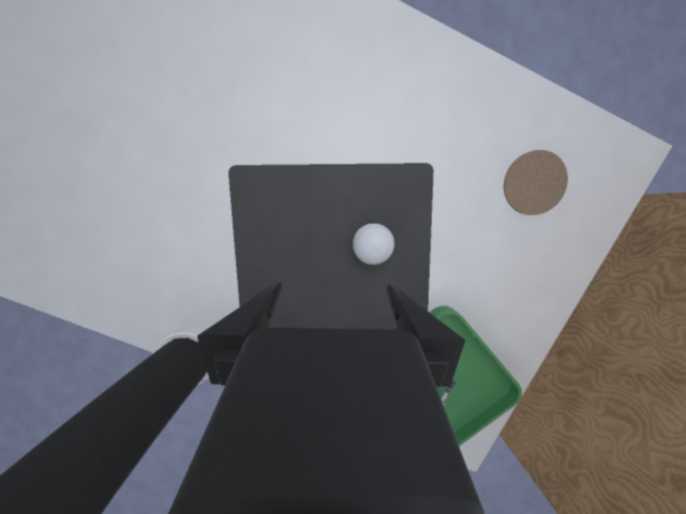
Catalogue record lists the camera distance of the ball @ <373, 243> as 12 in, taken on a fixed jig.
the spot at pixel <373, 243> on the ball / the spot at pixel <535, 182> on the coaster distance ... 9.6 in.
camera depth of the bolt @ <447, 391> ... 15.2 in.
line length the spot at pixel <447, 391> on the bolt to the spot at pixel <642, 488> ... 11.2 in.
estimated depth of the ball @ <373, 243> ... 12 in.
